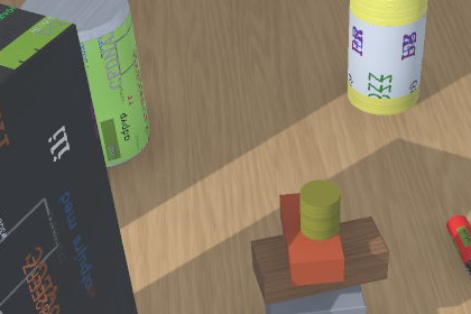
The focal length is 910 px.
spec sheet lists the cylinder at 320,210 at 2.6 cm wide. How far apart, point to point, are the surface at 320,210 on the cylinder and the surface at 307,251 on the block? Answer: 3.1 cm
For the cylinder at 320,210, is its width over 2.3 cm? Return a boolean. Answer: true
